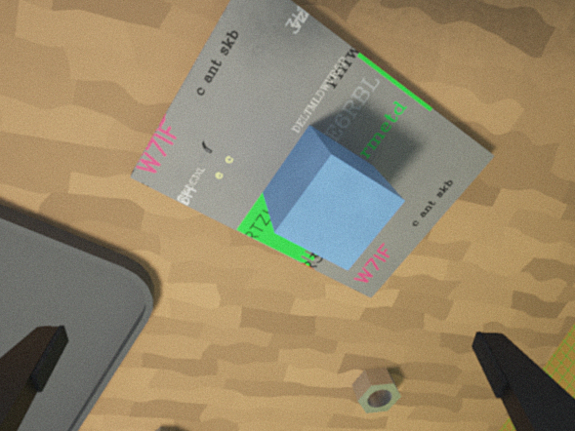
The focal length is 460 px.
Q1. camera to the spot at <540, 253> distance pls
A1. 351 mm.

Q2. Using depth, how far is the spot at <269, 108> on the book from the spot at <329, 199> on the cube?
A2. 64 mm.

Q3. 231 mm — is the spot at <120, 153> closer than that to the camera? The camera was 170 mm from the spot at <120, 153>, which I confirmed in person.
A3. Yes.

